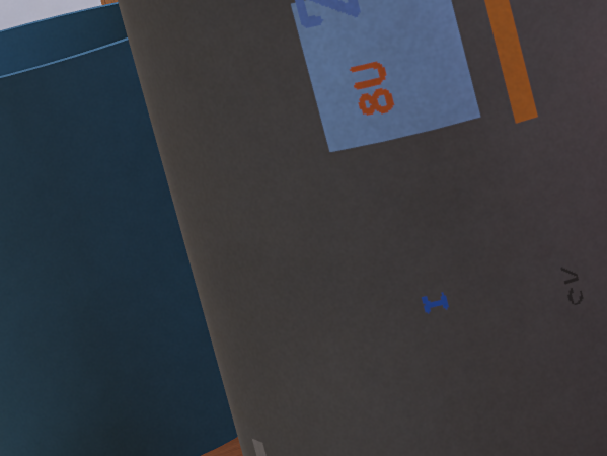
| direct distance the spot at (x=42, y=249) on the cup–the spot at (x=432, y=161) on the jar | 0.17 meters |
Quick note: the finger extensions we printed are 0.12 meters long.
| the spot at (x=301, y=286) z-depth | 0.41 meters |
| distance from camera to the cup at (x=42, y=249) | 0.55 meters |
